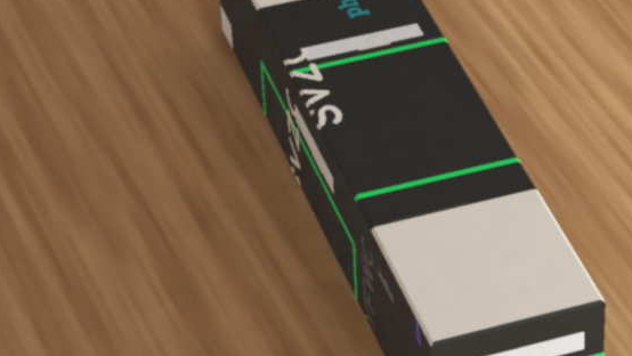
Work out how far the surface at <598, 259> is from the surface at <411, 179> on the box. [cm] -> about 6.4 cm
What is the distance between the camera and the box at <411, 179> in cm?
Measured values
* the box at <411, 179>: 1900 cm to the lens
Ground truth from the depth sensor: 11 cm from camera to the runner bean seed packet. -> That 1900 cm doesn't fit this picture. I'd estimate 68.4 cm.
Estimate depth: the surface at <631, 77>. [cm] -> about 77.6 cm
